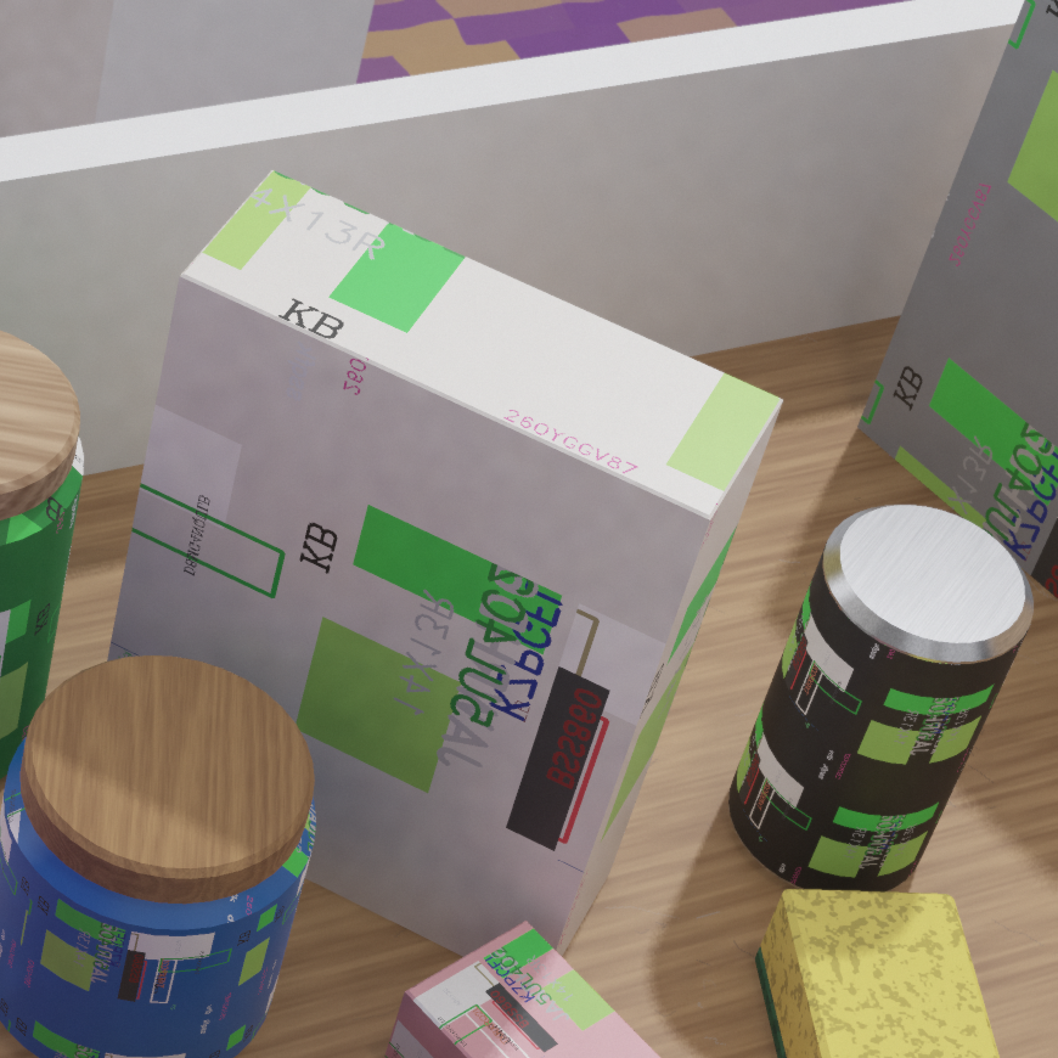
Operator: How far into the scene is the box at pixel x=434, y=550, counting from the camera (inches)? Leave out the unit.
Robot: 37.2
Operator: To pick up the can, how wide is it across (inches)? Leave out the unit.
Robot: 2.6
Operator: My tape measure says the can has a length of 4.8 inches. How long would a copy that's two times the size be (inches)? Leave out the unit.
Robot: 9.6
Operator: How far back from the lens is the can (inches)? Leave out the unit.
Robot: 37
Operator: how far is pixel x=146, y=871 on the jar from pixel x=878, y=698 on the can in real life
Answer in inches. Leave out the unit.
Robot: 8.8
